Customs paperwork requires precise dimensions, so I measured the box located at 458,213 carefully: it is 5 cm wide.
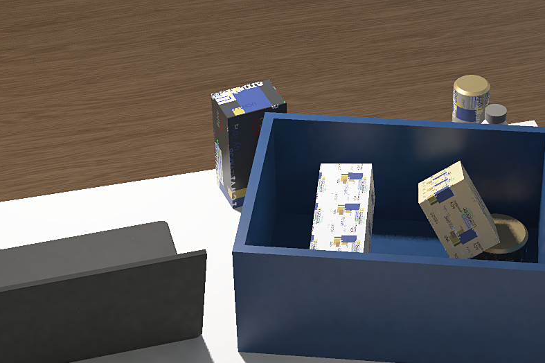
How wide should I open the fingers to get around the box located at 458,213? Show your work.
Physical size ≈ 5.0 cm, as given
Answer: 5.0 cm
